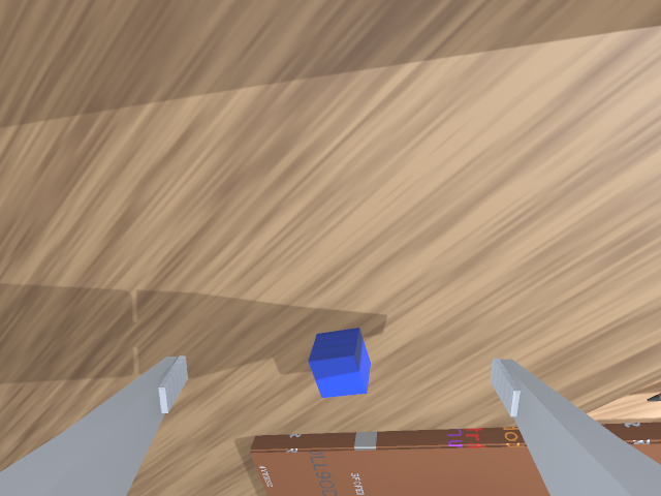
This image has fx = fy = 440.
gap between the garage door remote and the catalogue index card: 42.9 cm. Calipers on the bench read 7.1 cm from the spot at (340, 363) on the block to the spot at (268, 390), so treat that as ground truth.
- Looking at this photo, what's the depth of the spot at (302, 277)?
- approx. 22.5 cm
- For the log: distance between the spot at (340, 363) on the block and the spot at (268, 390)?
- 7.1 cm
